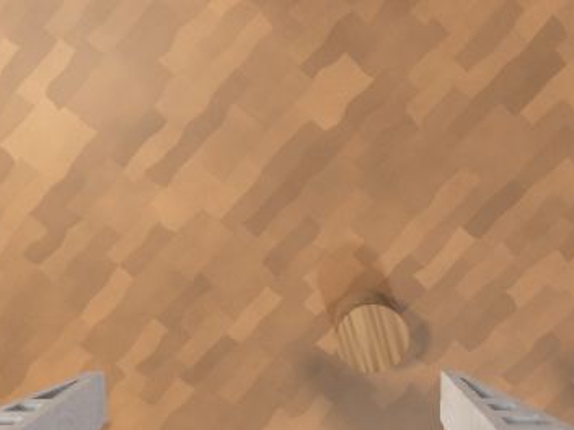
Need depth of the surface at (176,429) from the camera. 249 millimetres
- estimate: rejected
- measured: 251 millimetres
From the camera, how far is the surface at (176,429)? 251 millimetres
